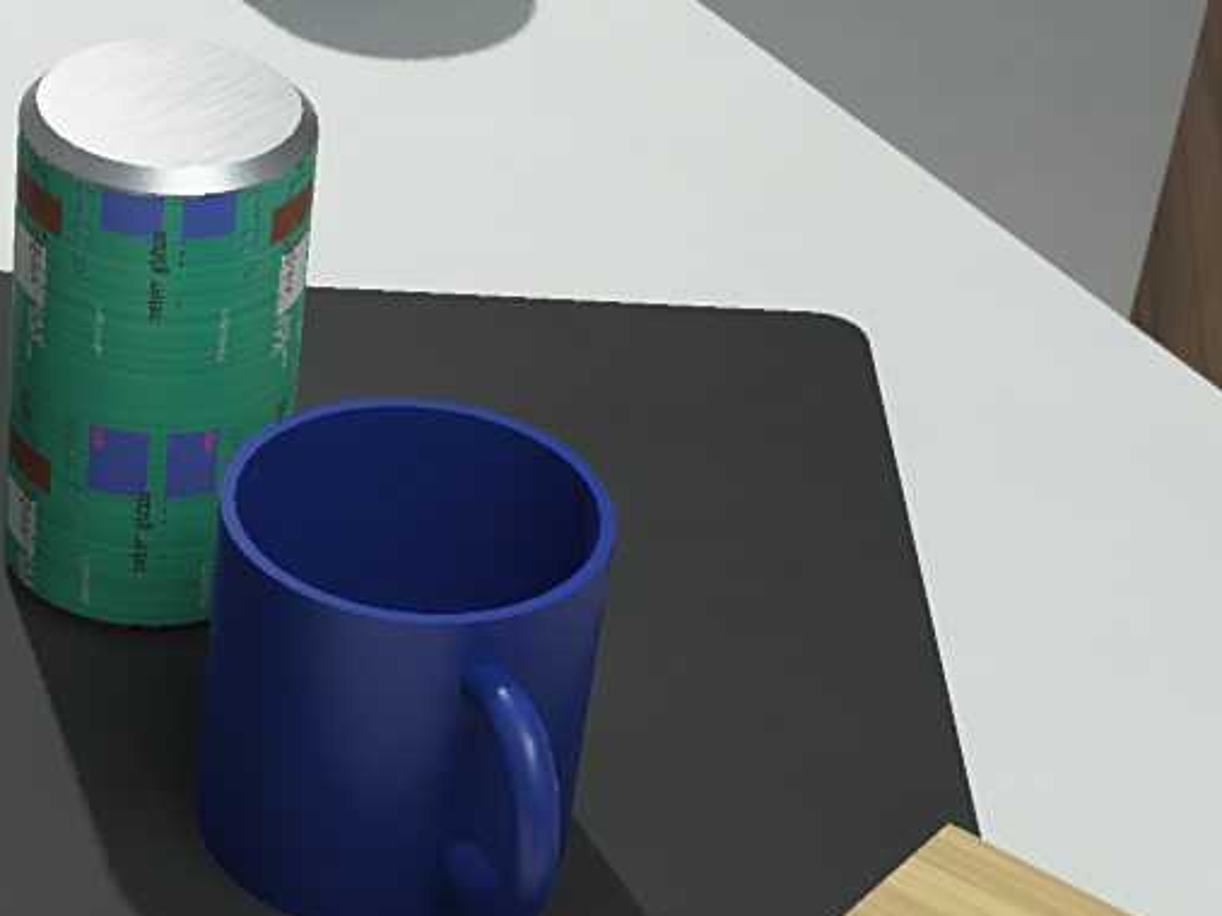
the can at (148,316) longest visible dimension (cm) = 13.4
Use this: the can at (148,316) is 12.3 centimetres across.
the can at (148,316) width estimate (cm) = 12.3
